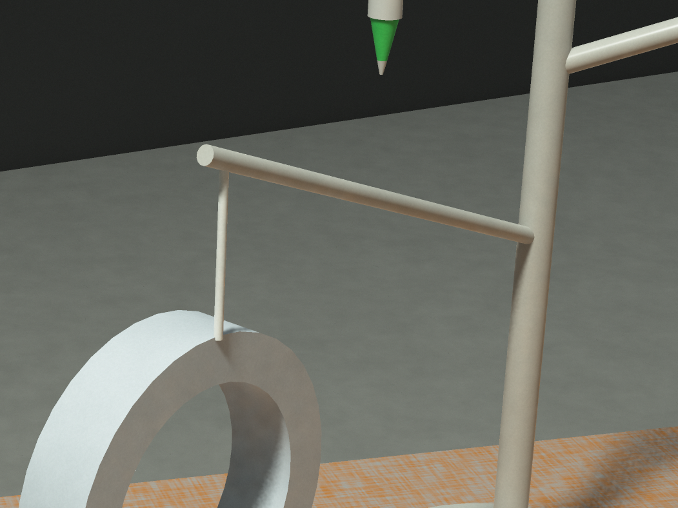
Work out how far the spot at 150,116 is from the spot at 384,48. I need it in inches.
129.5

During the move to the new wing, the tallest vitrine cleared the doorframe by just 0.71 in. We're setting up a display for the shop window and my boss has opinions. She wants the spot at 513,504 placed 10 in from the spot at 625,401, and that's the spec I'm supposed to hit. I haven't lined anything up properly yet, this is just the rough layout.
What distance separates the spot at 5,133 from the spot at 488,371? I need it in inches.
51.9

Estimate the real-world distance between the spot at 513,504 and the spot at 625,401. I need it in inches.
88.6

